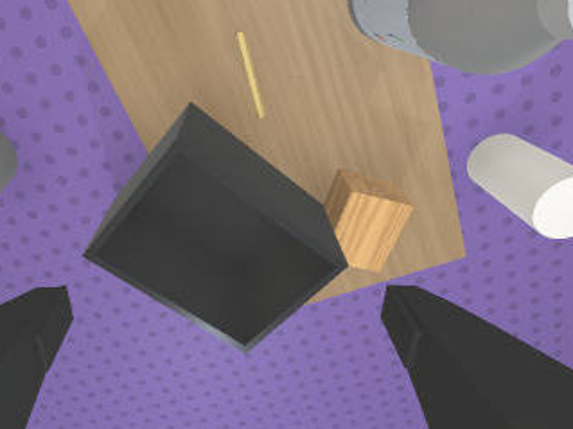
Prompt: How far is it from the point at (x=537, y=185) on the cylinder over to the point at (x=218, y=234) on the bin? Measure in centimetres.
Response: roughly 23.3 centimeters

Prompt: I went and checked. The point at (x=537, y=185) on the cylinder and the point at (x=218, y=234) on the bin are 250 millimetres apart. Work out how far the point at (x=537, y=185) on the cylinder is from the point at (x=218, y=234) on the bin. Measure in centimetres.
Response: No need to estimate: it's 25 centimeters.

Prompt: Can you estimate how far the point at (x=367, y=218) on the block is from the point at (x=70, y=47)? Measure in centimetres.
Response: 27 centimeters

